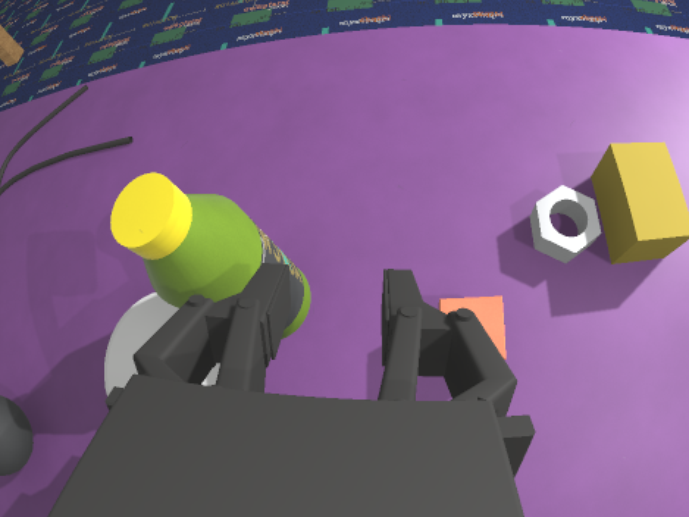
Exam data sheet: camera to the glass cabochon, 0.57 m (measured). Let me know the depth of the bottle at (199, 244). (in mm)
157 mm
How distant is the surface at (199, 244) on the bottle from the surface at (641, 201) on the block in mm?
228 mm
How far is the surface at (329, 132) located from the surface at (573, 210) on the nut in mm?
179 mm
